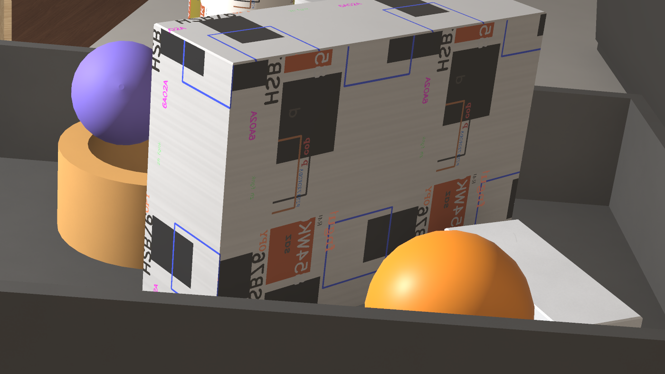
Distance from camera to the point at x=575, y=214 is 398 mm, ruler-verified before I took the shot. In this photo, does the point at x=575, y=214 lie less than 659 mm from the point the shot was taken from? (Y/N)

Y.

